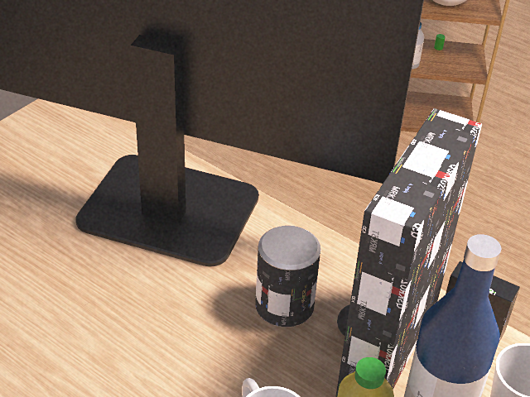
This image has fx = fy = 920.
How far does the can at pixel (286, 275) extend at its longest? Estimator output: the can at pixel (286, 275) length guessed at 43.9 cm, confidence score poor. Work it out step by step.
Distance ≈ 110.7 cm
Edge pixels: (285, 327), (290, 226)
Size in pixels = sqrt((290 - 285)^2 + (327 - 226)^2) = 101 px
Physical size = distance * size in pixels / focal length = 110.7 * 101 / 920 = 12.2 cm
